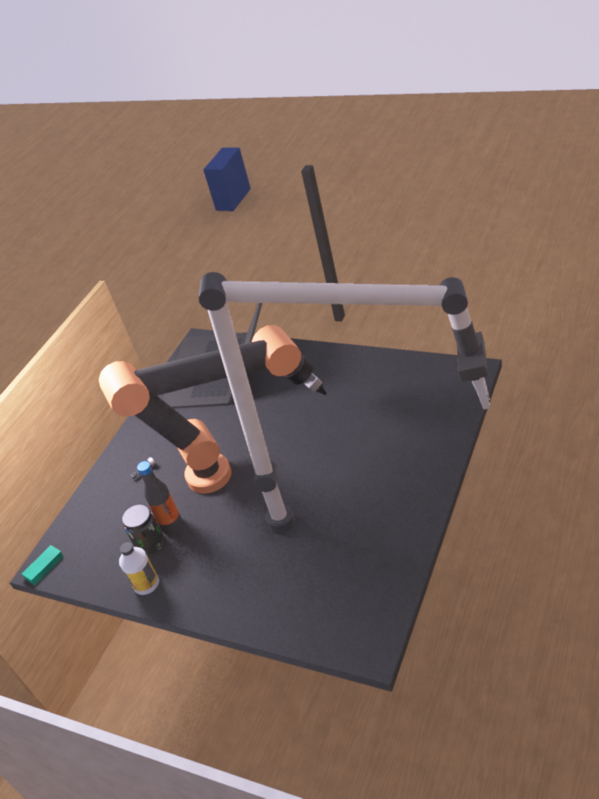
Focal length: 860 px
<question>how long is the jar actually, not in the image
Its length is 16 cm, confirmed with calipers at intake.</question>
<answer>16 cm.</answer>
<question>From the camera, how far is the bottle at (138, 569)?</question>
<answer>257 cm.</answer>
